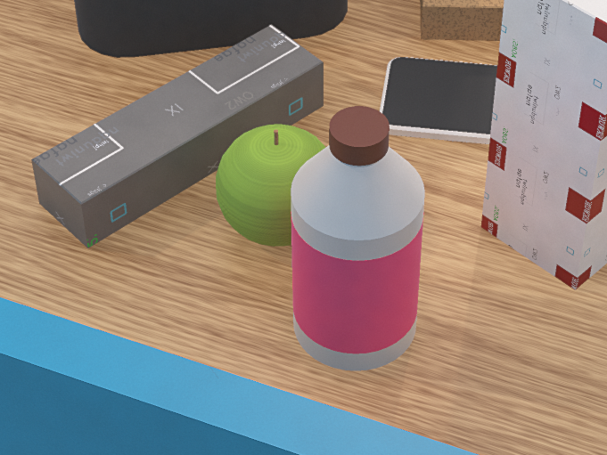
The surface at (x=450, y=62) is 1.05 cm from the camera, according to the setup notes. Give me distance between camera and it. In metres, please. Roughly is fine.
1.05 cm can't be right. It looks like about 1.05 m.
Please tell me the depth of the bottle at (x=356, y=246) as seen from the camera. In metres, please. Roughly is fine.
0.81 m
